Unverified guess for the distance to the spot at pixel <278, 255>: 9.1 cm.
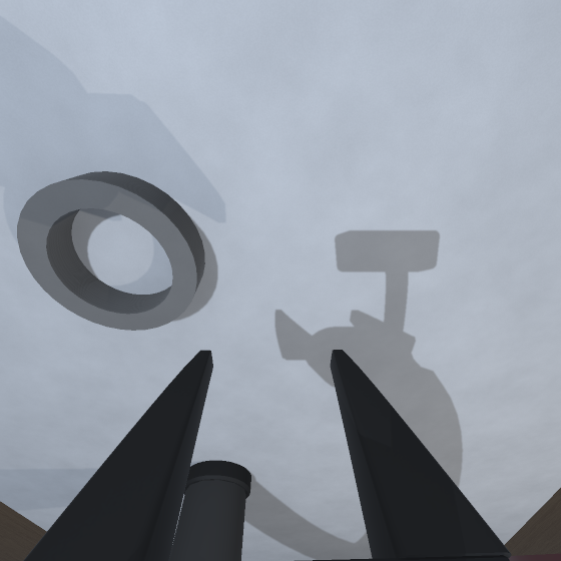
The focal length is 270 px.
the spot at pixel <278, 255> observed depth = 19.7 cm
